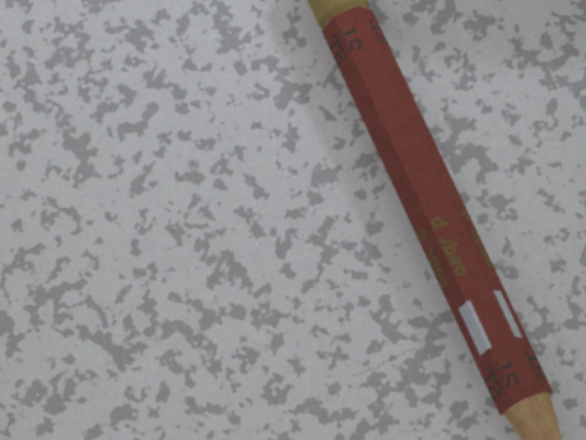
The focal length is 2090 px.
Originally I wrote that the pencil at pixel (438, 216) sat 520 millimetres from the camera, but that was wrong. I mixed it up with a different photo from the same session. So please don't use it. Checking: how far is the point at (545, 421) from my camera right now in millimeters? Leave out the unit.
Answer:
275
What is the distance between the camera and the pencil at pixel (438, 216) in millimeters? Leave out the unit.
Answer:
283
